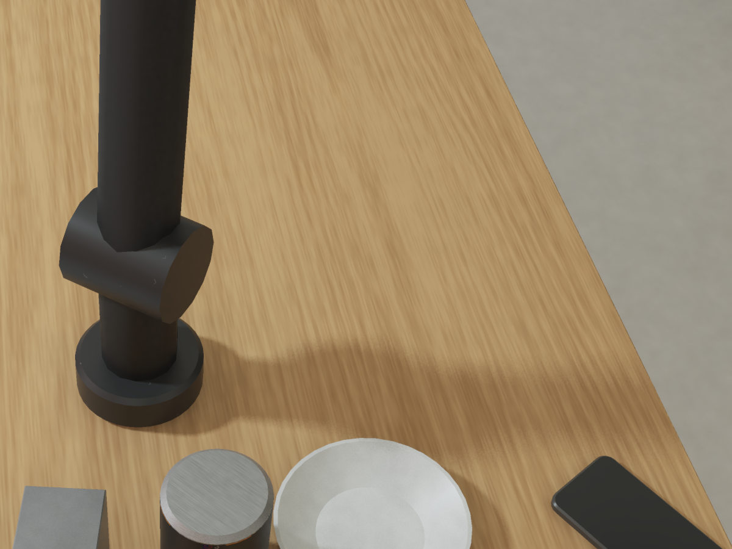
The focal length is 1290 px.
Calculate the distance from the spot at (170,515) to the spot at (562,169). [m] 1.998 meters
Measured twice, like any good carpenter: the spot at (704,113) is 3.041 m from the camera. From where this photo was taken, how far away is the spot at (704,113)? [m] 3.041 meters
